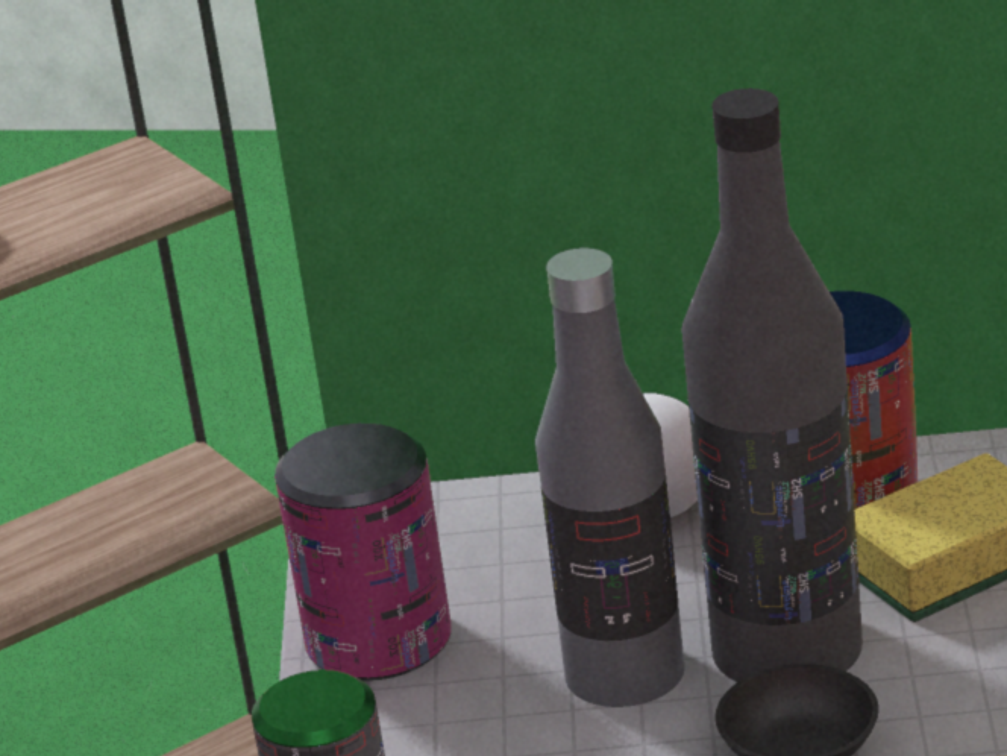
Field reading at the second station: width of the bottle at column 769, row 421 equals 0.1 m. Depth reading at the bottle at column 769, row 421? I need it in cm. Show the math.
Actual size ≈ 10.0 cm (given)
Opposite edges: (687, 389), (845, 375)
Apparent size = √((845 - 687)² + (389 - 375)²) = 159 px
Focal length ≈ 3340 px
Distance = focal length × actual size / apparent size = 3340 × 10.0 / 159 = 210.1 cm
